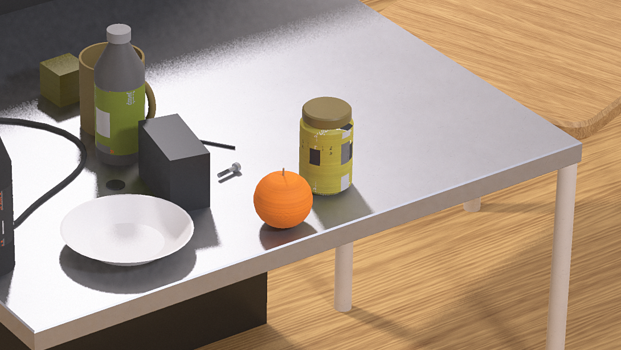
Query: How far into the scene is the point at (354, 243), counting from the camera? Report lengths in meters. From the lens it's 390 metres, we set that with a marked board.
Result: That 390 metres doesn't fit this picture. I'd estimate 4.94 metres.
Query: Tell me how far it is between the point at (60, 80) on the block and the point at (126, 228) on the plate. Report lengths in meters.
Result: 0.33 metres.
